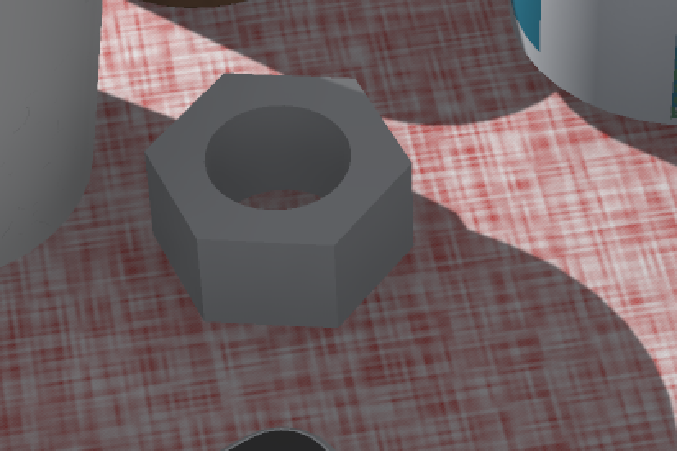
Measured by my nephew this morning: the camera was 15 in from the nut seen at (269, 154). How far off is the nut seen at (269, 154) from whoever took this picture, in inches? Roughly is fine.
15 in
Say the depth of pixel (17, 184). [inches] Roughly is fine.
14 in
